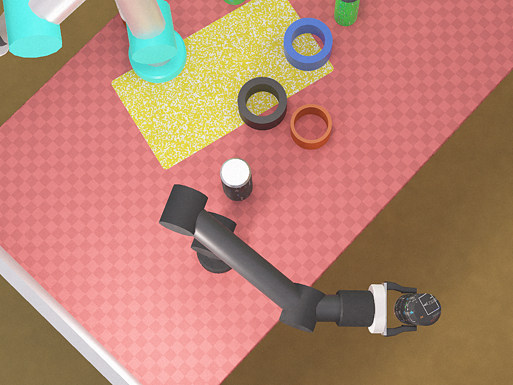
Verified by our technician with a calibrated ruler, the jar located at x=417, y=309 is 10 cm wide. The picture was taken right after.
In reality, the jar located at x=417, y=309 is 10 cm wide.
